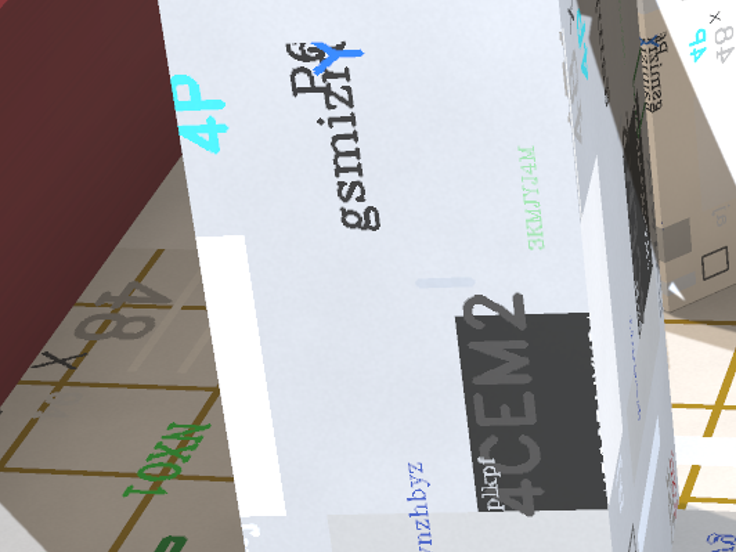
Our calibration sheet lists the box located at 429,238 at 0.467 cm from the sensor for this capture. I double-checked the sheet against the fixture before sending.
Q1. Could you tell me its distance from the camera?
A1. Roughly 0.467 metres. The 0.467 cm figure must have the wrong number or unit.

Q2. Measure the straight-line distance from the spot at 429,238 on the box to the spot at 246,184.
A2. ~0.028 metres

